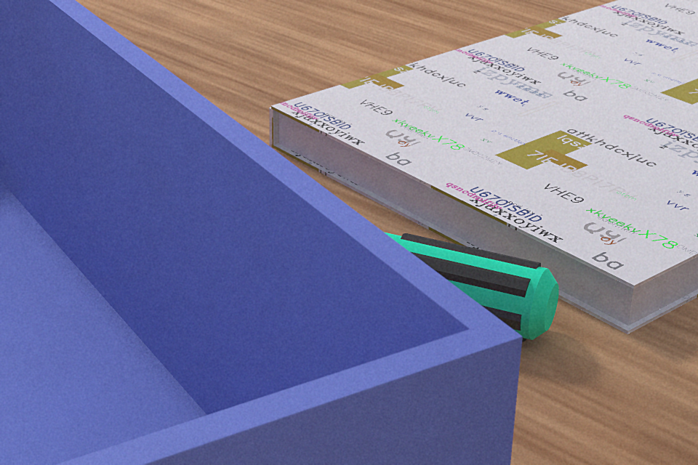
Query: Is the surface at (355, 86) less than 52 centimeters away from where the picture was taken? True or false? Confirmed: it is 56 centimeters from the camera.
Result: False.
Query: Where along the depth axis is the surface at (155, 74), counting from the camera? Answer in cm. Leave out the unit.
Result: 36
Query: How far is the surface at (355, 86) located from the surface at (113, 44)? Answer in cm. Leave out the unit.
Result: 19
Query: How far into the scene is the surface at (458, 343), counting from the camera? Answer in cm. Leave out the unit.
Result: 25
